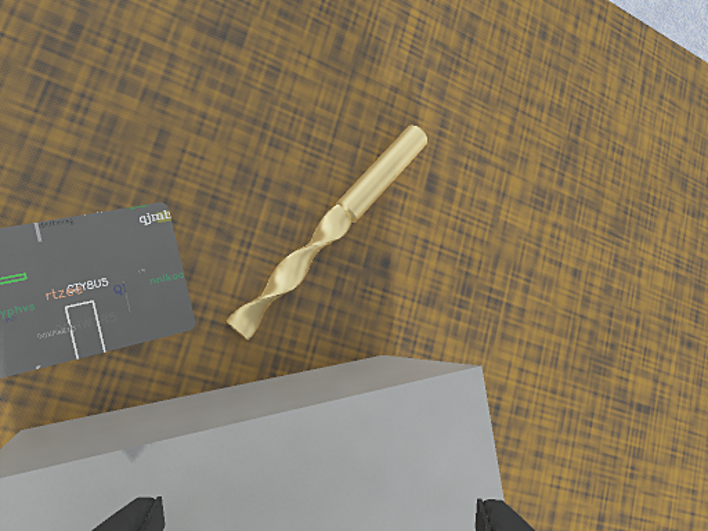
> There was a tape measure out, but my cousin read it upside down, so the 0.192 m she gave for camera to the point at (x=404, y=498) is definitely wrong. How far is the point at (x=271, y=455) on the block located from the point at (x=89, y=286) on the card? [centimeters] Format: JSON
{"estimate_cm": 10.8}
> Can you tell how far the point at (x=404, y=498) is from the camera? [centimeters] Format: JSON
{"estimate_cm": 17.1}
